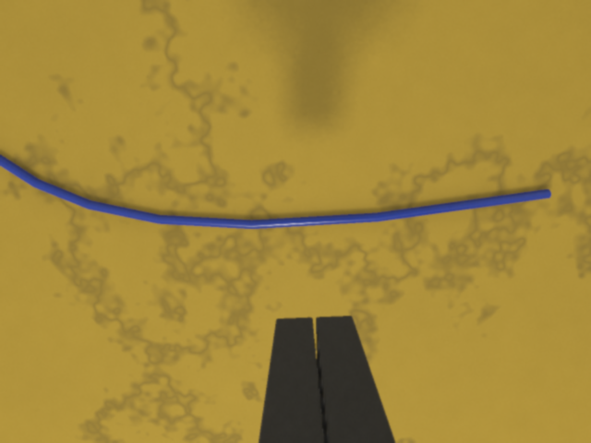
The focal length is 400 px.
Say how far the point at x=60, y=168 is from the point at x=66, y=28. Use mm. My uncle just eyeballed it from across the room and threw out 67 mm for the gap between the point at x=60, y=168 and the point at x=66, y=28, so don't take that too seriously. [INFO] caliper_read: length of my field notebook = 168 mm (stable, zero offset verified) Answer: 59
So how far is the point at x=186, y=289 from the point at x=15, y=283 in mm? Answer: 84
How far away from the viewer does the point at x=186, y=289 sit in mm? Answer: 199
